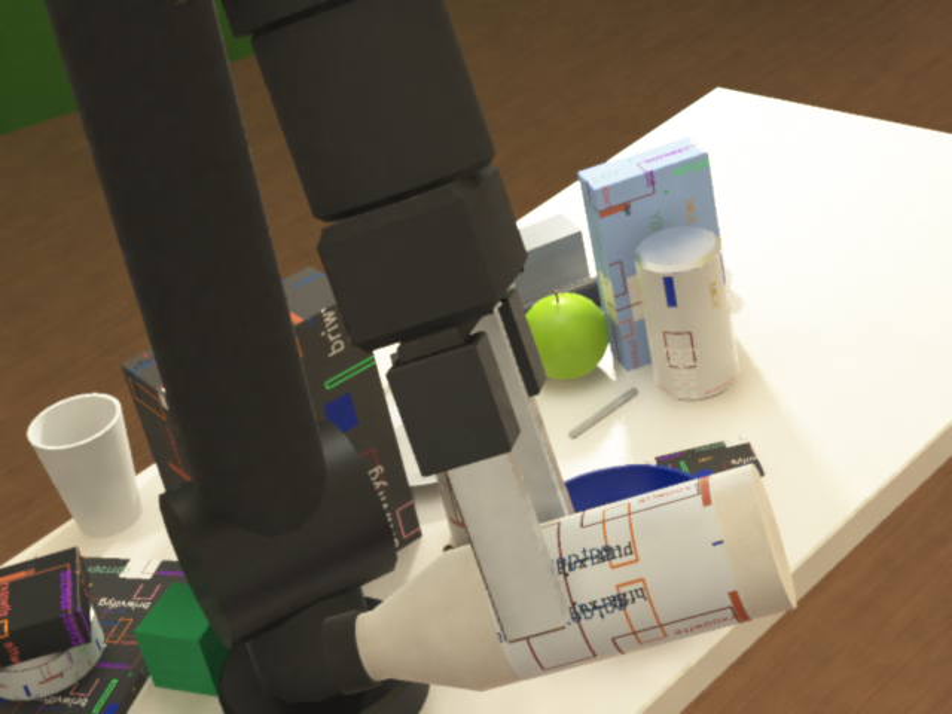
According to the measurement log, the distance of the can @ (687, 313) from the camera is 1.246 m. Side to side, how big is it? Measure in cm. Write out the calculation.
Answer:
Distance from the camera = 124.6 cm (given)
Edge pixels: (646, 320), (729, 306)
Span in pixels = sqrt((729 - 646)^2 + (320 - 306)^2) = 84 px
Focal length ≈ 1810 px
Physical span = distance from the camera * span in pixels / focal length = 124.6 * 84 / 1810 = 5.8 cm
